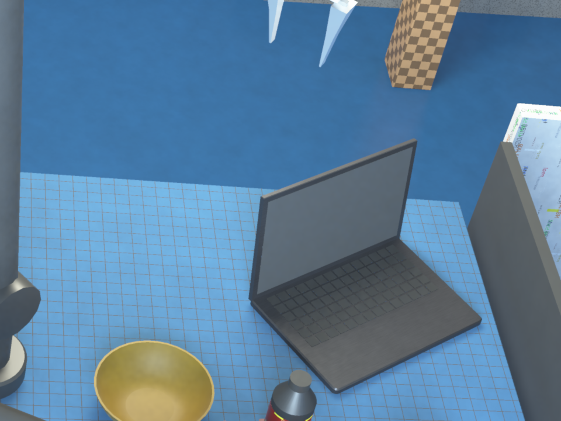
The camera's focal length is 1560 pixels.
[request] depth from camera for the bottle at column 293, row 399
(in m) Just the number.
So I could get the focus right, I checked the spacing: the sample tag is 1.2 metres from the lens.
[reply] 2.09
